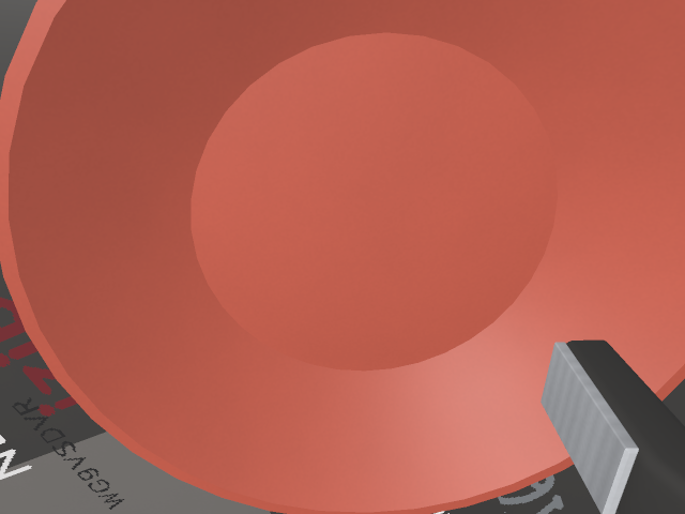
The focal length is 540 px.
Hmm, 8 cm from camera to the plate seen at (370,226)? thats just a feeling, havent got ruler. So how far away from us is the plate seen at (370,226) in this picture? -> 12 cm
